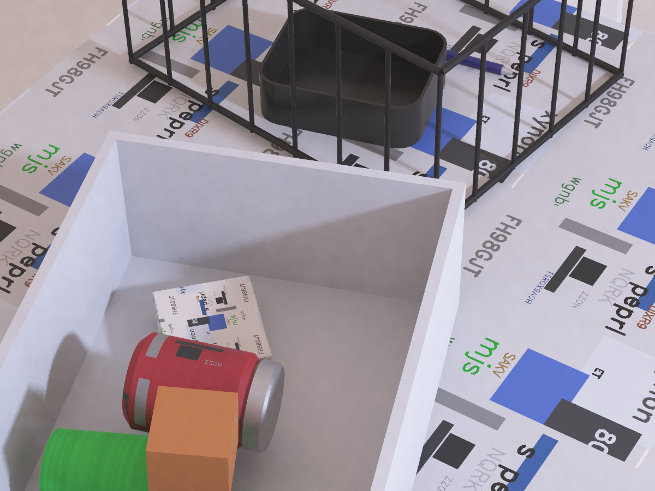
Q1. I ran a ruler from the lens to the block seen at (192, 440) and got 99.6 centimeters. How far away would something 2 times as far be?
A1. 199.2 centimeters

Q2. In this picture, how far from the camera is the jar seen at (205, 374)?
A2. 107.7 centimeters

